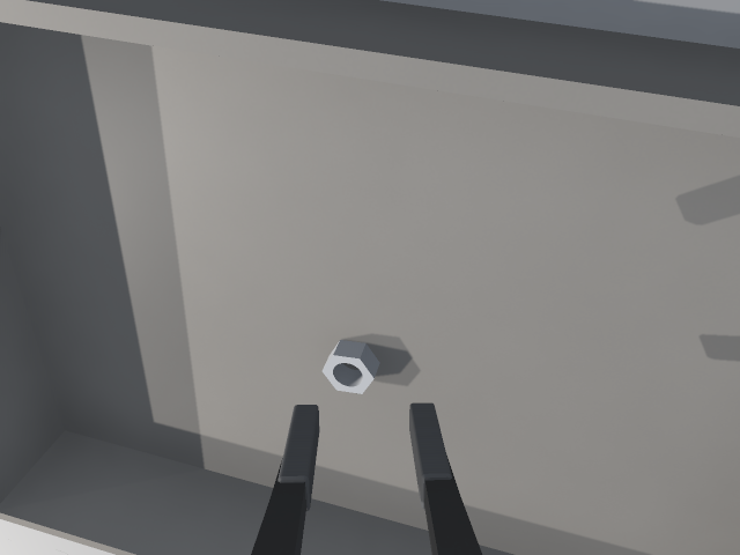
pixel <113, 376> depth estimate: 250 millimeters
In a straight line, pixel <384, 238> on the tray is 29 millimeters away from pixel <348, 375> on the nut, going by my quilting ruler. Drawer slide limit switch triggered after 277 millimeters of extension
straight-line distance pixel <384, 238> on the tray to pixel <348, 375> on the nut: 29 millimeters
